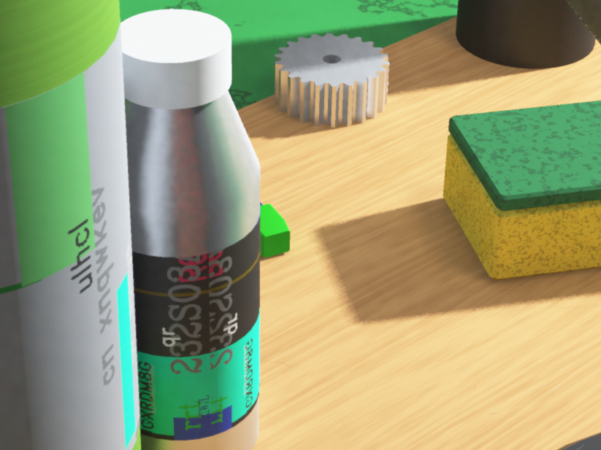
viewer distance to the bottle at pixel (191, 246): 0.409 meters
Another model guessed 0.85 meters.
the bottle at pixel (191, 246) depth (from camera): 0.409 meters
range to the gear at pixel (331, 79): 0.617 meters
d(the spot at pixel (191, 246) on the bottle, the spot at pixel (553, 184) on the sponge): 0.162 meters
